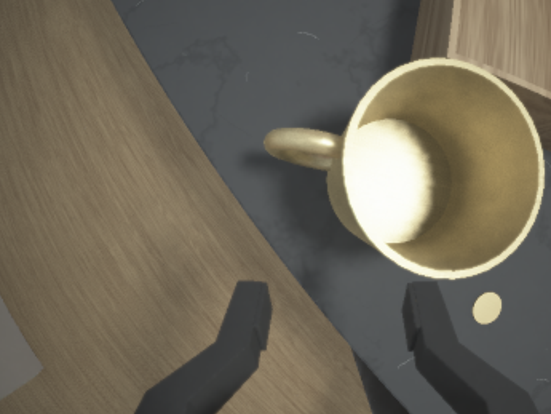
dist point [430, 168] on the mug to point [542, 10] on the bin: 19.8 cm
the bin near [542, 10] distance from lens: 20.6 cm
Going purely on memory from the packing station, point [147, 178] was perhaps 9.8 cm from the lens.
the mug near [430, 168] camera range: 21.8 cm
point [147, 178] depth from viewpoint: 108.9 cm
